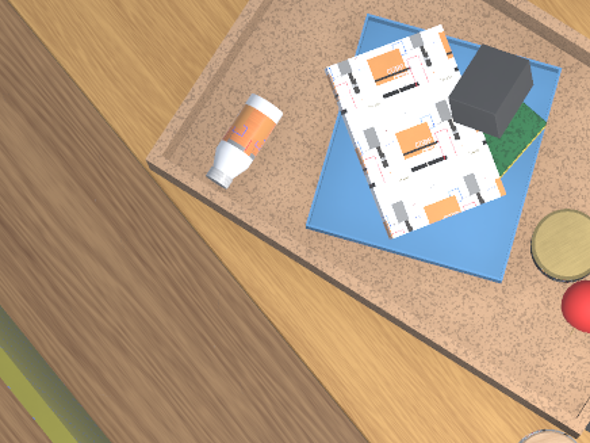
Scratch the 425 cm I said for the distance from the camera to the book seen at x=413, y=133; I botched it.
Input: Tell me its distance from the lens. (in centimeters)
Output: The range from the camera to the book seen at x=413, y=133 is 352 cm.
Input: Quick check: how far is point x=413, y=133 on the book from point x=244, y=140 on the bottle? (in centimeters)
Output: A string stretched from point x=413, y=133 on the book to point x=244, y=140 on the bottle would measure 20 cm.
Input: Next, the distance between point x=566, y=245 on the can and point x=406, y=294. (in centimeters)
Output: In the real scene, point x=566, y=245 on the can and point x=406, y=294 are separated by 20 cm, point to point.
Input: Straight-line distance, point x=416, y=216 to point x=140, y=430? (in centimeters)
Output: The vector from point x=416, y=216 to point x=140, y=430 has a length of 98 cm.
